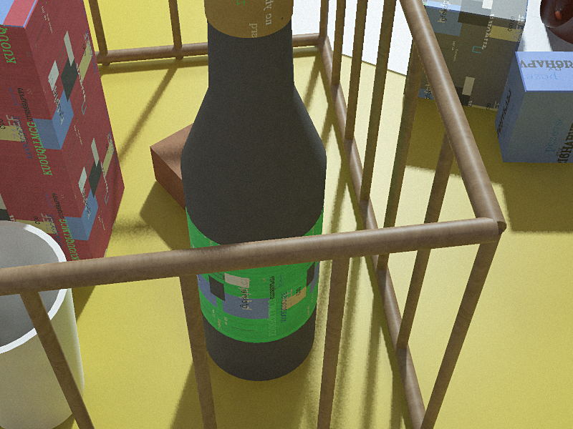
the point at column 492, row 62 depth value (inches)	21
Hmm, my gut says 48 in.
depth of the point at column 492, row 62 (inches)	21
